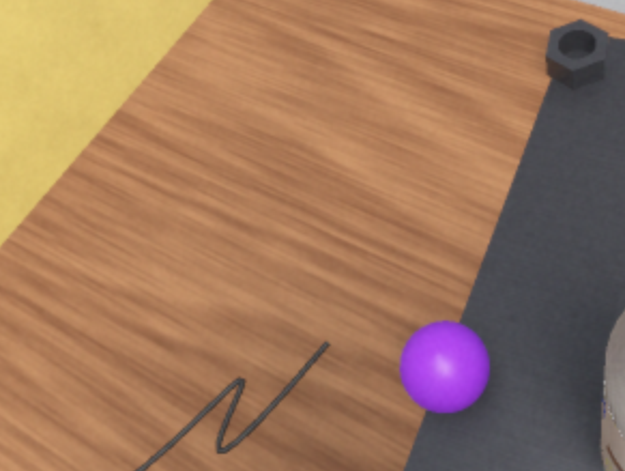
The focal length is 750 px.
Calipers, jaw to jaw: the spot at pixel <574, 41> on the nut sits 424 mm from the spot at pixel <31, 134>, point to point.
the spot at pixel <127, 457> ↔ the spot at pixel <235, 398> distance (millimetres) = 57
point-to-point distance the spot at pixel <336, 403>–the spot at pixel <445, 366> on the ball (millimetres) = 72
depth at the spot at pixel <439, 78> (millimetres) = 433
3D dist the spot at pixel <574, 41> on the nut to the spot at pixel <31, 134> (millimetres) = 424
